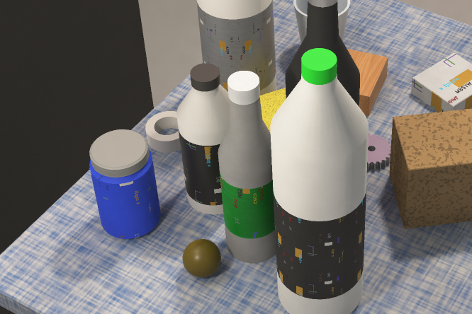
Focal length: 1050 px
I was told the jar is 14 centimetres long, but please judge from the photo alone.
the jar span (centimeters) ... 12.1
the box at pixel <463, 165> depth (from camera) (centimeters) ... 110.5
